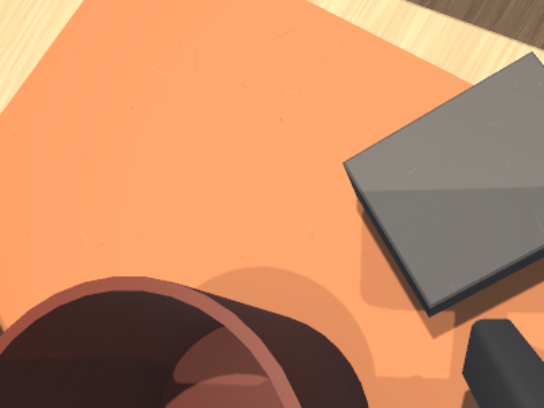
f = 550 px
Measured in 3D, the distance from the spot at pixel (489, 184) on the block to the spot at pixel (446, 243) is 0.021 m.
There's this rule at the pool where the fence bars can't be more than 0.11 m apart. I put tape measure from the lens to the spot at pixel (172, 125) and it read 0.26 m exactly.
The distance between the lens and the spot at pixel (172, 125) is 0.26 m.
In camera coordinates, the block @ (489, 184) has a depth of 0.173 m.
